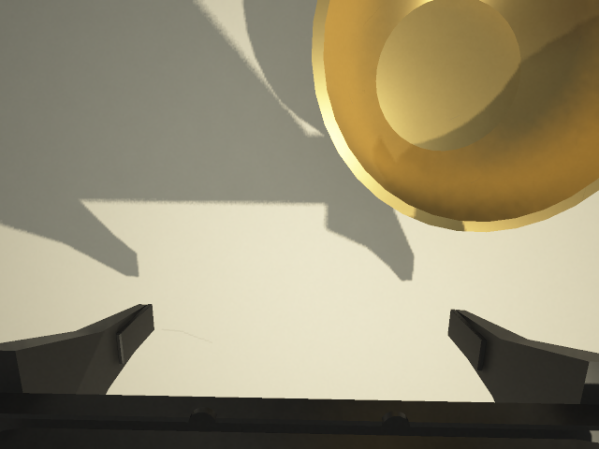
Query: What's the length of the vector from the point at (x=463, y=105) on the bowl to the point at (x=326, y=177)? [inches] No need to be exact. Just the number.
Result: 2
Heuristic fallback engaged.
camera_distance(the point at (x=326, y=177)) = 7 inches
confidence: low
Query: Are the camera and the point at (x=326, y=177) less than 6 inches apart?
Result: yes
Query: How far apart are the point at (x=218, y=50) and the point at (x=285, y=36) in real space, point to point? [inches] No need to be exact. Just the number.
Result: 1
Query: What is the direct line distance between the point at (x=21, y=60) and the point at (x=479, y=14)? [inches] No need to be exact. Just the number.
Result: 6
